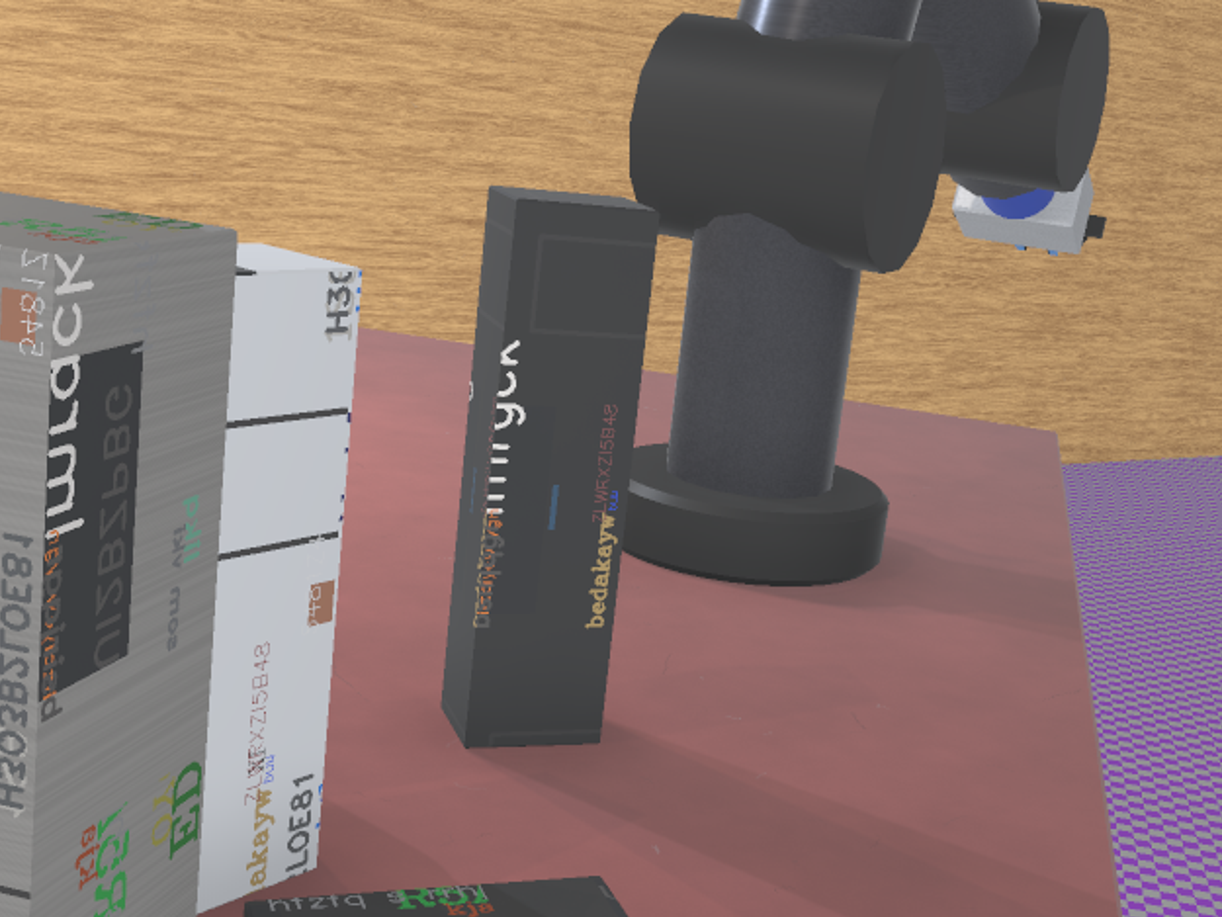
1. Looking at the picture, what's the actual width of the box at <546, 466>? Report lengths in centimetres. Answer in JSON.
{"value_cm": 5.4}
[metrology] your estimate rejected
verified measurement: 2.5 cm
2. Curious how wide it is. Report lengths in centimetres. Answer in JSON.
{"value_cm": 2.5}
